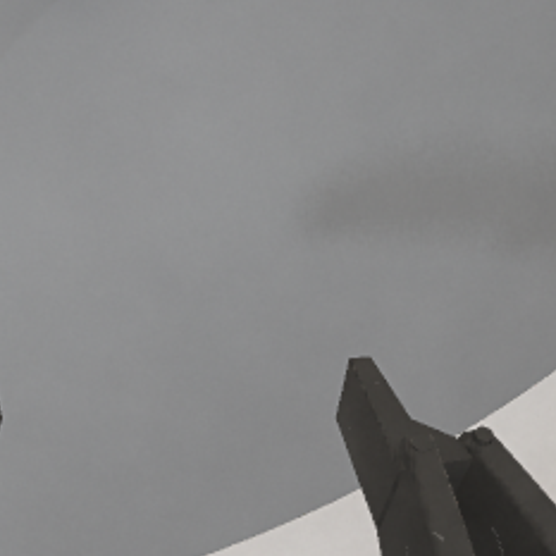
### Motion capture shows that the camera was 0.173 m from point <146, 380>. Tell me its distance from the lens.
0.173 m

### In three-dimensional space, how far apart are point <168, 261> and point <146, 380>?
0.042 m

